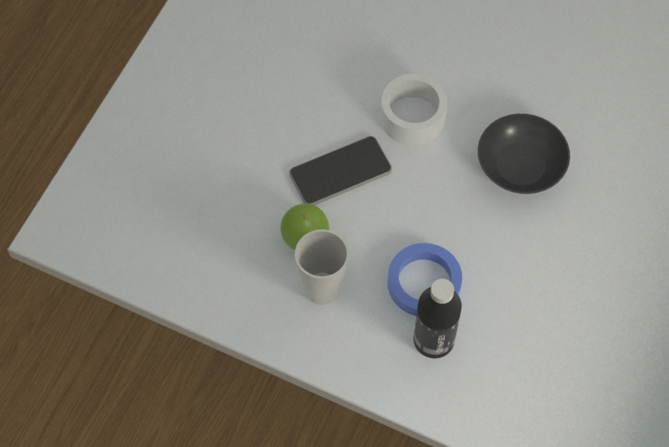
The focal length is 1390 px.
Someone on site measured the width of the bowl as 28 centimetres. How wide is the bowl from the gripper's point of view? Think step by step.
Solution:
Real span = 28.0 cm (as stated)
So the width is 28.0 cm.
